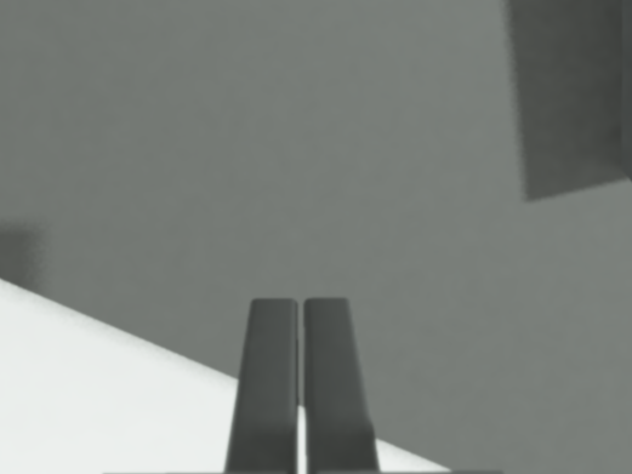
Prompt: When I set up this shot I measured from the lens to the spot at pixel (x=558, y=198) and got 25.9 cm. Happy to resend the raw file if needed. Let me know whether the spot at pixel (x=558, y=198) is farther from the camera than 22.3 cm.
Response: yep

